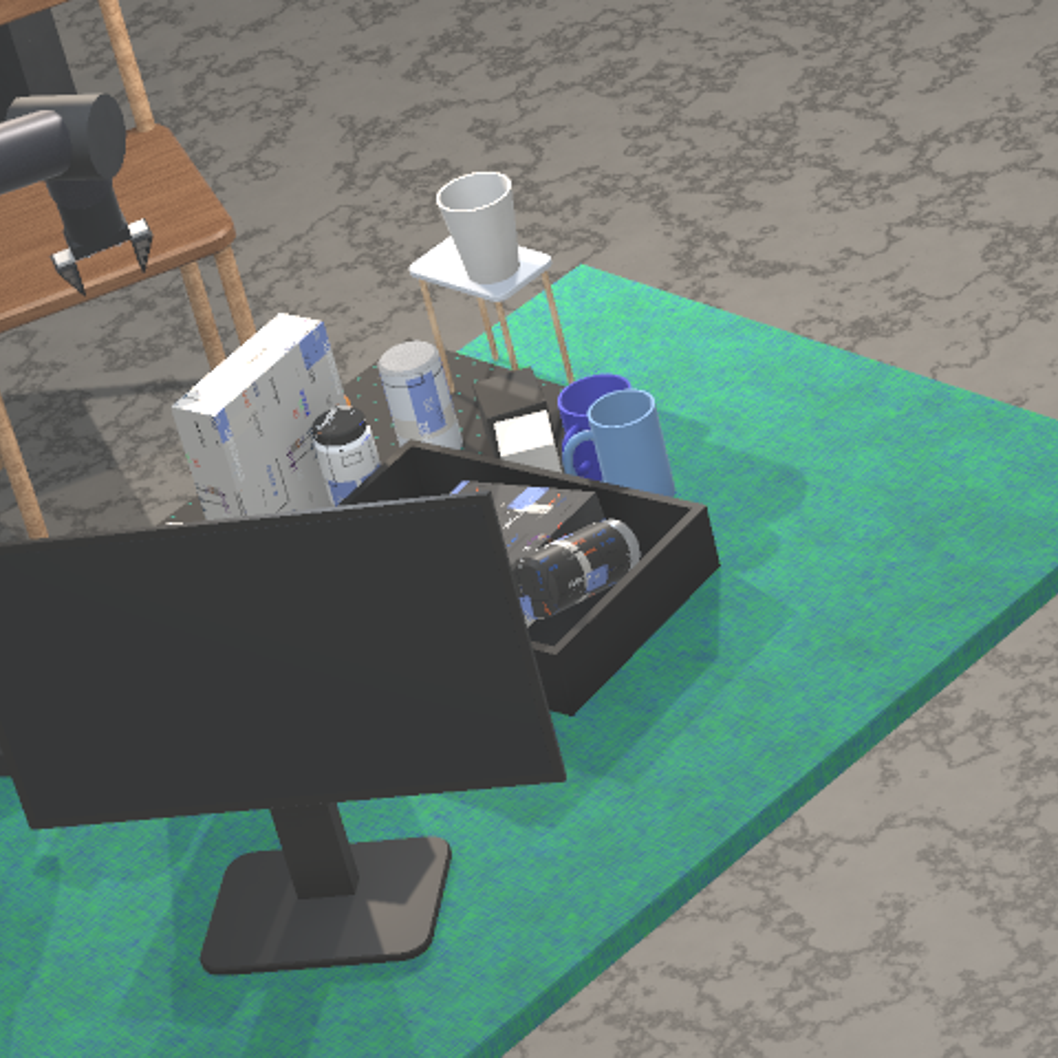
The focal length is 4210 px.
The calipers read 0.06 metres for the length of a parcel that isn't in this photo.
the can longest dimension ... 0.11 metres
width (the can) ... 0.07 metres
